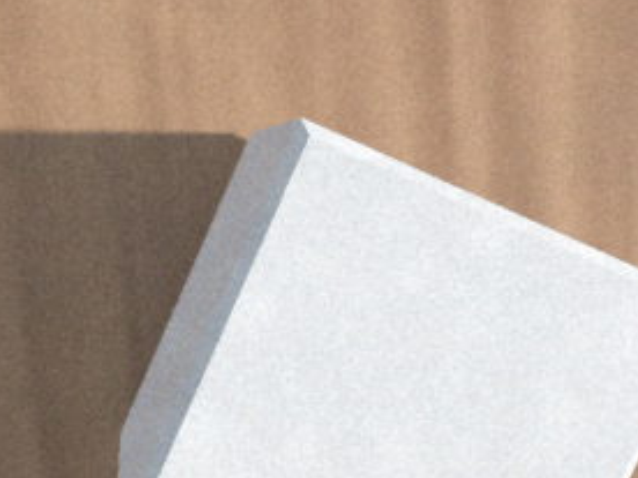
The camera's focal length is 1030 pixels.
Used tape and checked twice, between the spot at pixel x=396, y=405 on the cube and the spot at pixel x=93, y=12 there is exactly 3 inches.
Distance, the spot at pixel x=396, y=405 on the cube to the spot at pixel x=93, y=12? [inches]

3 inches

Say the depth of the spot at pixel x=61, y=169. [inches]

6 inches

